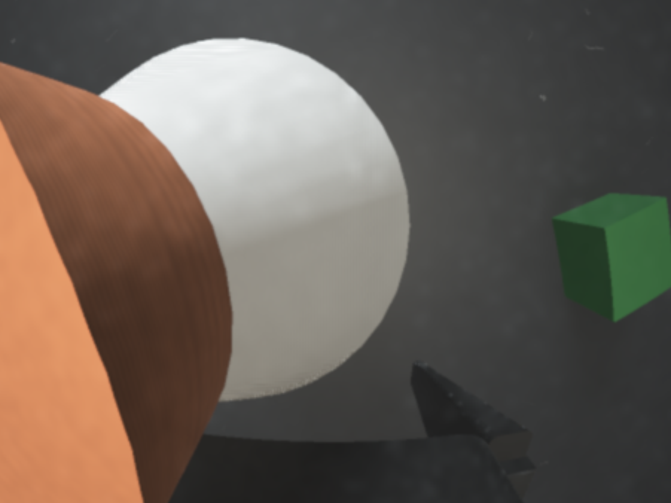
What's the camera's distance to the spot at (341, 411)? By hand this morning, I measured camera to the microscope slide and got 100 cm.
Approx. 21.9 cm.
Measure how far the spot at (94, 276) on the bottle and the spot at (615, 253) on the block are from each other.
Approx. 20.4 cm.
